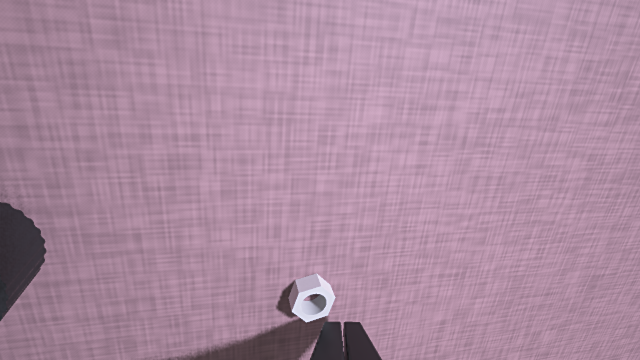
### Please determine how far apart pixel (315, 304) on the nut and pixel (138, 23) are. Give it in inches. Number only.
4.7

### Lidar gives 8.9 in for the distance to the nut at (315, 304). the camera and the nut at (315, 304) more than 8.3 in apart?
Yes

